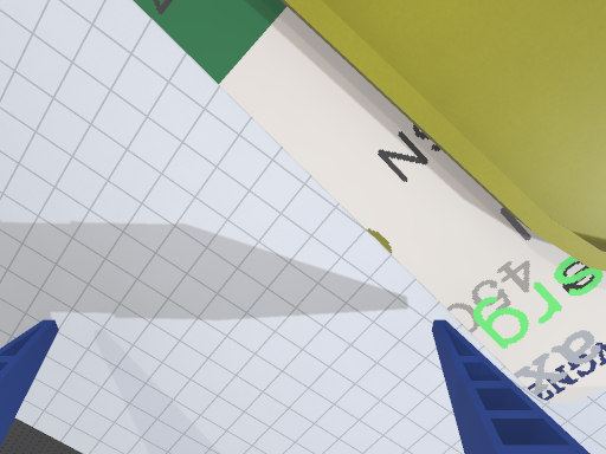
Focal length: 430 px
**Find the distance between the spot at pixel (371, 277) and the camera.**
The z-distance from the camera to the spot at pixel (371, 277) is 5 inches.

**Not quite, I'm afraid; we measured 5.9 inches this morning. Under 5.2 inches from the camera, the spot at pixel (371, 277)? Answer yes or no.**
no

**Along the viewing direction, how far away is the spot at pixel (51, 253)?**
The distance between the lens and the spot at pixel (51, 253) is 5.9 inches.

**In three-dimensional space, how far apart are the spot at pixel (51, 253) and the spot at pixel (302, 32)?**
A string stretched from the spot at pixel (51, 253) to the spot at pixel (302, 32) would measure 4.4 inches.

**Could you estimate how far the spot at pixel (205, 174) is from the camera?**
The spot at pixel (205, 174) sits 5.4 inches from the camera.

